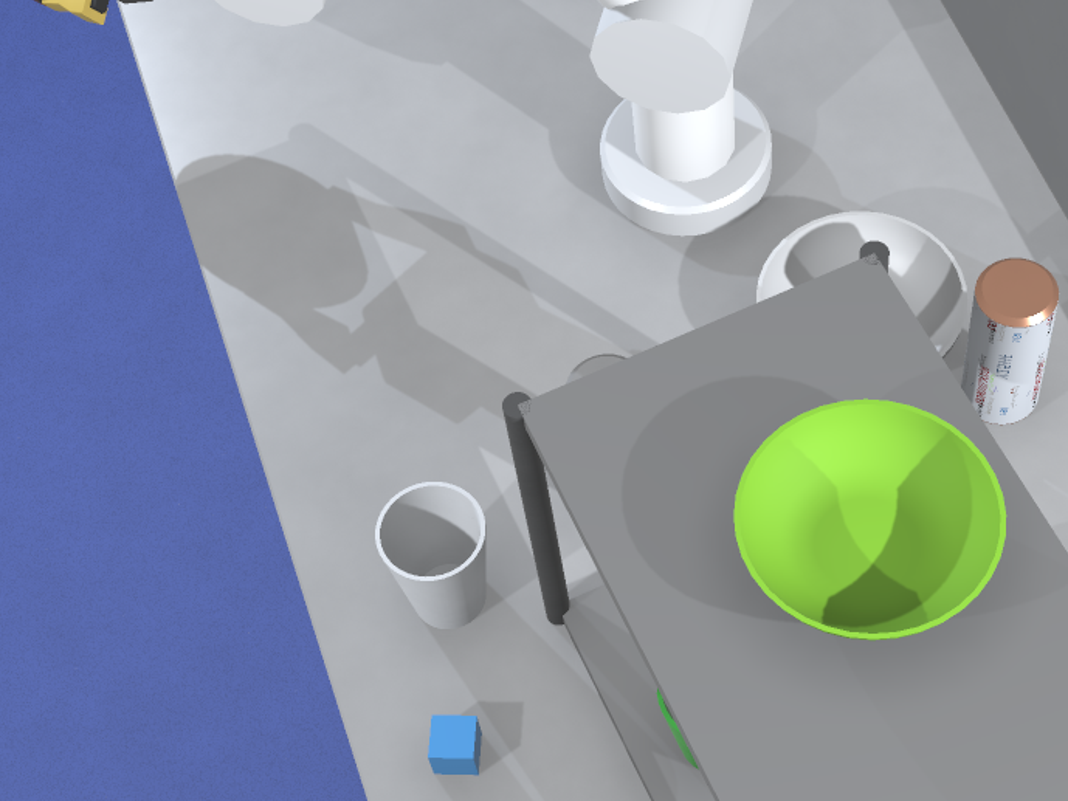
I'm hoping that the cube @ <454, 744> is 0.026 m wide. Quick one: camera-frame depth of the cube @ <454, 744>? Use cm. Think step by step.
Physical span ~ 3.2 cm
Edge pixels: (430, 744), (479, 746)
Span in the image = sqrt((479 - 430)**2 + (746 - 744)**2) = 49 px
Focal length ~ 2190 px
Depth = focal length * physical span / span in the image = 2190 * 3.2 / 49 = 143.0 cm
